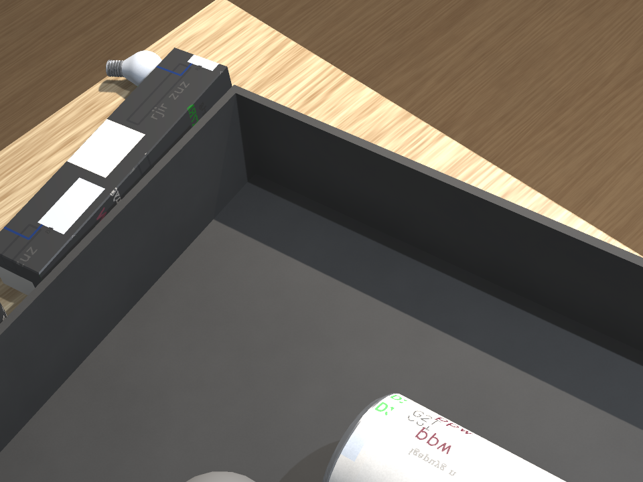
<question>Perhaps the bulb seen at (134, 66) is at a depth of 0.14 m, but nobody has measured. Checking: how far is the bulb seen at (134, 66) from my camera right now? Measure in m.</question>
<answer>0.824 m.</answer>
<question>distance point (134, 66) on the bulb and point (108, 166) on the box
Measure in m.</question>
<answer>0.106 m.</answer>
